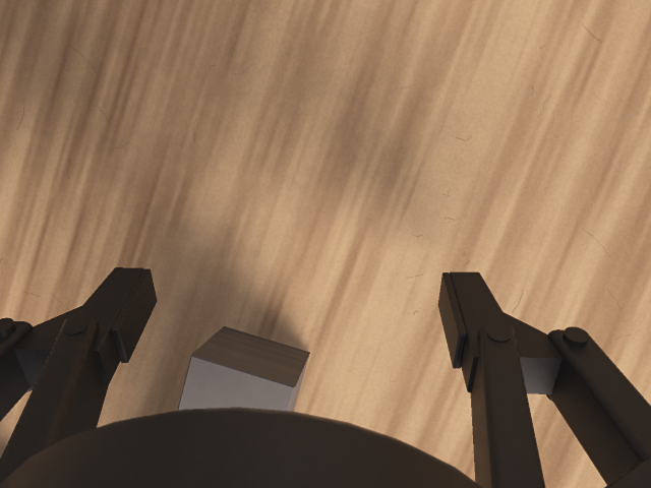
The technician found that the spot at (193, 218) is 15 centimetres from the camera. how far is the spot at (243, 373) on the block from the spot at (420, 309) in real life 5.1 centimetres.
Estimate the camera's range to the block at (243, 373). 12.4 centimetres.
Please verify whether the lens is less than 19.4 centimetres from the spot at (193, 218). Yes.
